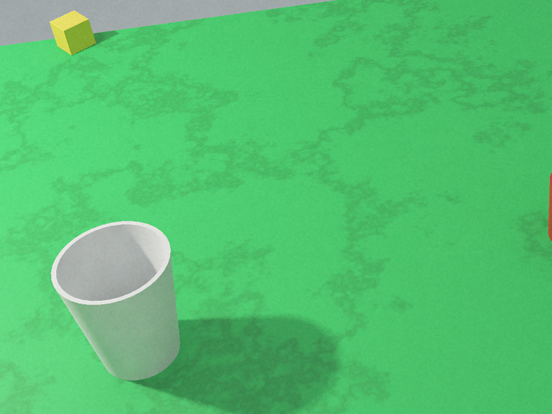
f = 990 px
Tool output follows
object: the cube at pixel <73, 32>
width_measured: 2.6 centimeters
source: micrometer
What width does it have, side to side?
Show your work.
Physical span ≈ 2.6 cm, as given
Answer: 2.6 cm
